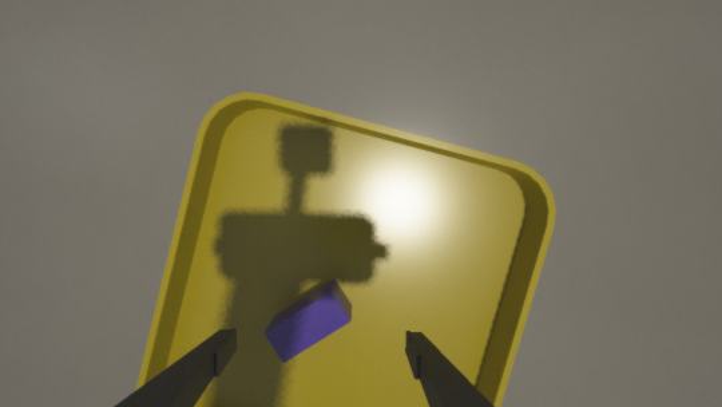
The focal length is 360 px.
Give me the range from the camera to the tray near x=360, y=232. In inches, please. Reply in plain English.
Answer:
Close to 12.3in.
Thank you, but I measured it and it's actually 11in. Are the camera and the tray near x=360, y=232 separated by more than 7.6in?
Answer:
yes
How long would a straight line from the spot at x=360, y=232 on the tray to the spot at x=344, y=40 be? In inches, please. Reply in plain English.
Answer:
5.8in
